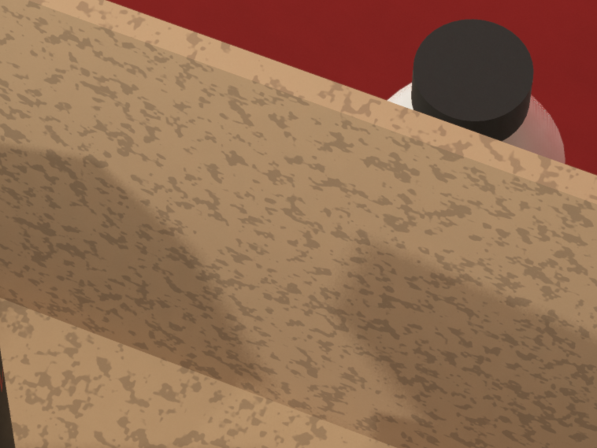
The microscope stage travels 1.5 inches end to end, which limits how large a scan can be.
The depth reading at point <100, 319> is 36.5 inches.
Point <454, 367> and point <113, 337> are 4.6 inches apart.
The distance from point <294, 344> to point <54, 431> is 3.1 inches.
